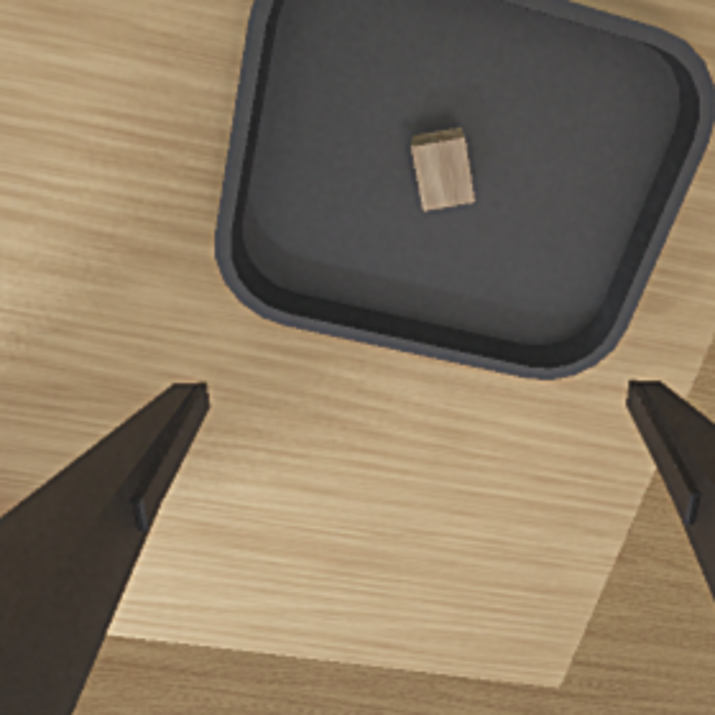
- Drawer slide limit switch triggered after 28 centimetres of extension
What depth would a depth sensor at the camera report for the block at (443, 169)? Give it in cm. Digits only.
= 26
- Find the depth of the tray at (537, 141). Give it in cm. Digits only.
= 26.8
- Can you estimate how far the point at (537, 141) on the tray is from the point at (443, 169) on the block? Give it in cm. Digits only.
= 5.1
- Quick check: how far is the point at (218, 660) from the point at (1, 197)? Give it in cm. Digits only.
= 152.6
